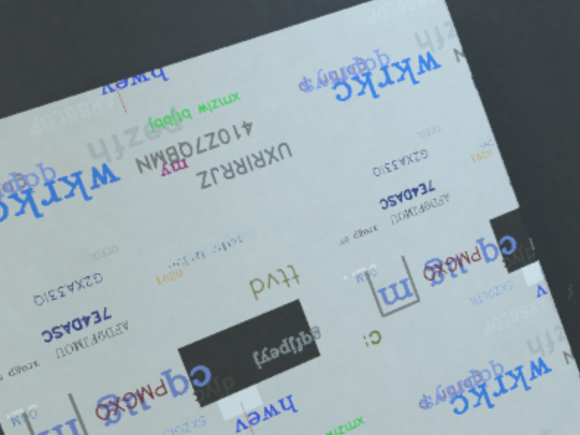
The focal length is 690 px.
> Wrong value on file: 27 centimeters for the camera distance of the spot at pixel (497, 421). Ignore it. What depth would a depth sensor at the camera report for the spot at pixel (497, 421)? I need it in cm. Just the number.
21.2
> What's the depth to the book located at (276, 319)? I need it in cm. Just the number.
20.2
